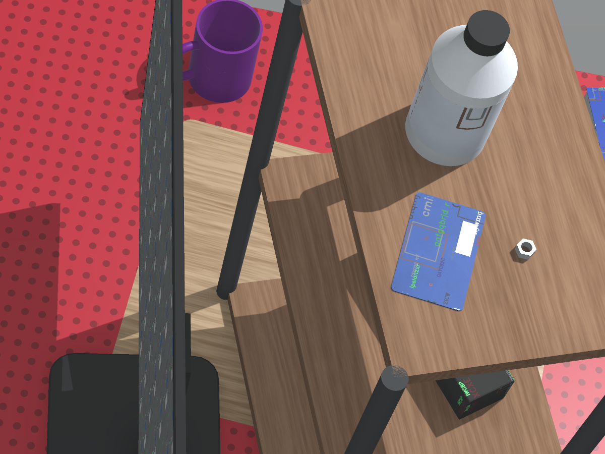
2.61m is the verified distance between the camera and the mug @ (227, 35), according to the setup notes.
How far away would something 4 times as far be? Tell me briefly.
It works out to 10.44m.
